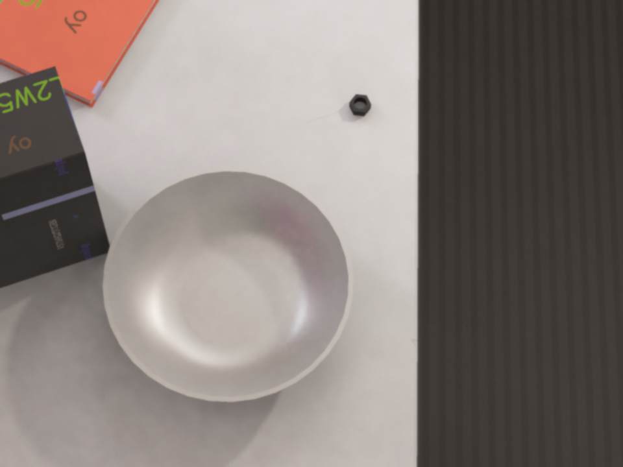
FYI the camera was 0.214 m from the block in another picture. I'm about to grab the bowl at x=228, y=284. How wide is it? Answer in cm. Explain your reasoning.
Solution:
Distance ≈ 97.8 cm
Opposite edges: (103, 299), (351, 268)
Apparent size = √((351 − 103)² + (299 − 268)²) = 250 px
Focal length ≈ 1590 px
True size = distance × apparent size / focal length = 97.8 × 250 / 1590 = 15.4 cm
